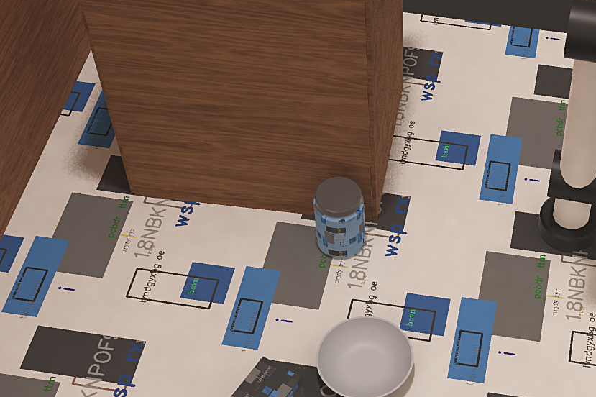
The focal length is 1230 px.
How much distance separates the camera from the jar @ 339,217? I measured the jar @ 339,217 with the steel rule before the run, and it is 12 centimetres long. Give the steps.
Real size = 12.0 cm (as stated)
Endpoints: (336, 177), (342, 258)
Size in pixels = sqrt((342 - 336)^2 + (258 - 177)^2) = 81 px
Depth = focal length * real size / size in pixels = 1230 * 12.0 / 81 = 182.2 cm
